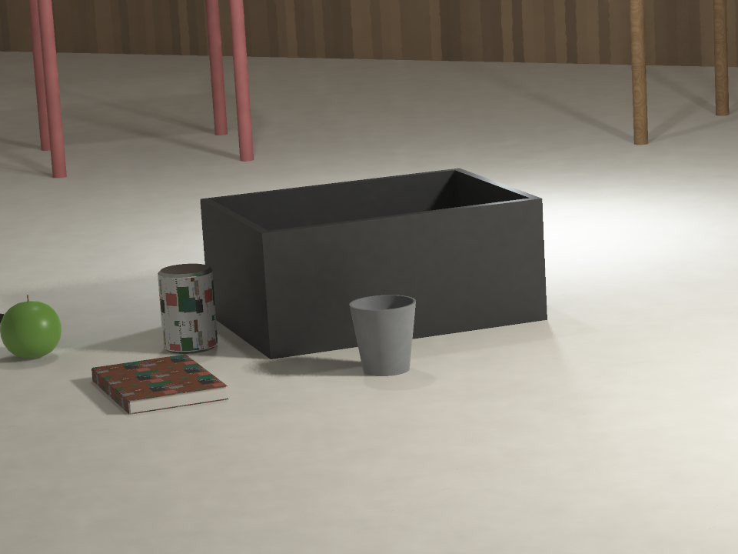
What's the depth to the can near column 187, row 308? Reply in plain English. I'd estimate 10 feet.
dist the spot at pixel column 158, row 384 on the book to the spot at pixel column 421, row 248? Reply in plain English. I get 1.4 feet.
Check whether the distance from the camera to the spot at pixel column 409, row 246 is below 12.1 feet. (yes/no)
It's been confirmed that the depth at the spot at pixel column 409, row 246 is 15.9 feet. no
